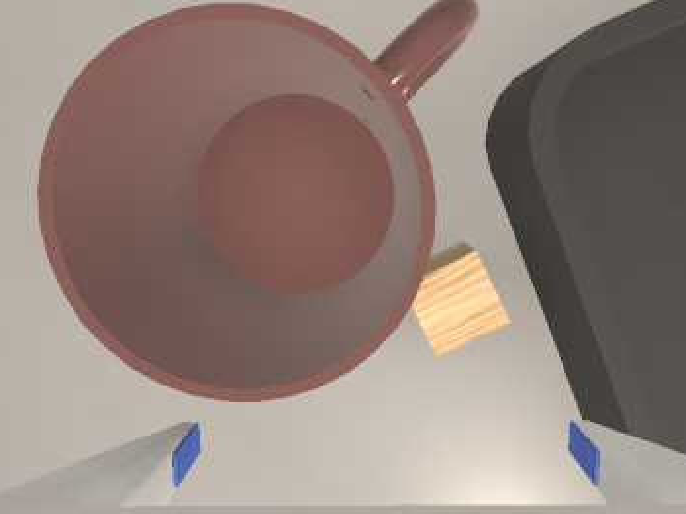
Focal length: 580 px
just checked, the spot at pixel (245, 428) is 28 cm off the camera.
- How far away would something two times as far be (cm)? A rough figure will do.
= 56
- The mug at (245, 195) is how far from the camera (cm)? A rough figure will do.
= 26
